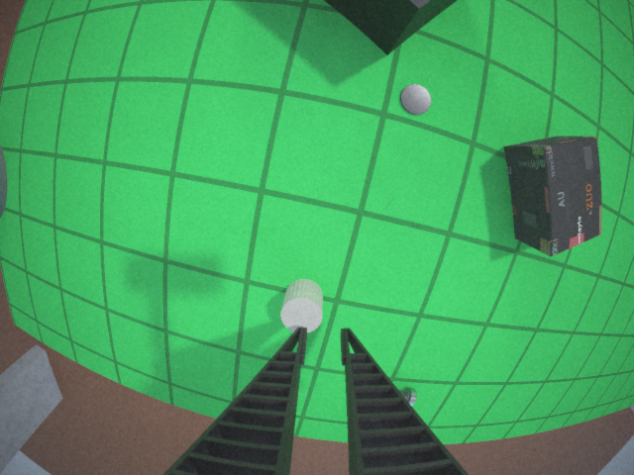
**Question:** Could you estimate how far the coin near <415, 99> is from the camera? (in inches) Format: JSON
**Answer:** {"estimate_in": 6}

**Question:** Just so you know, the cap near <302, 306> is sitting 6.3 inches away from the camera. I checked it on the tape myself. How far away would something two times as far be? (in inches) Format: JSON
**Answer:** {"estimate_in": 12.6}

